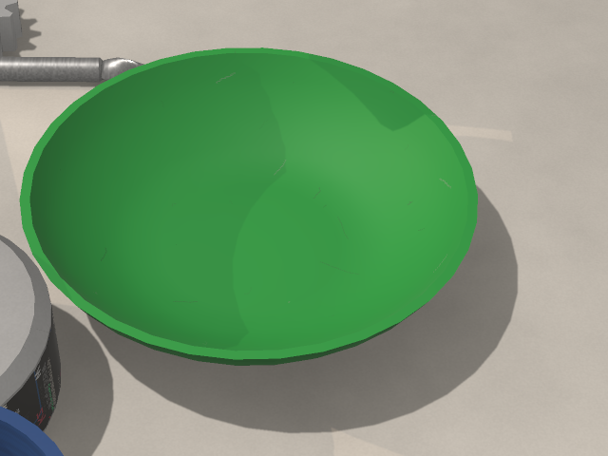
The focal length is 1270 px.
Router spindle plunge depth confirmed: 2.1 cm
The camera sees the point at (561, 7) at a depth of 51.3 cm.
